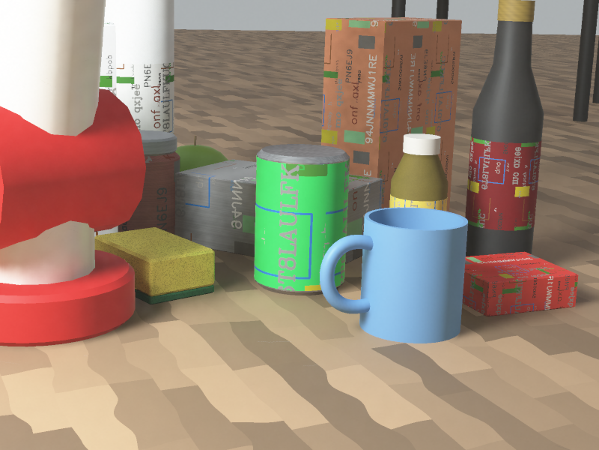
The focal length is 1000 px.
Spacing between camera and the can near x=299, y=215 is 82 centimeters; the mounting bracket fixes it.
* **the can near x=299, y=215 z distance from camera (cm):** 82
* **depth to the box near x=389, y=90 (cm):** 100.9
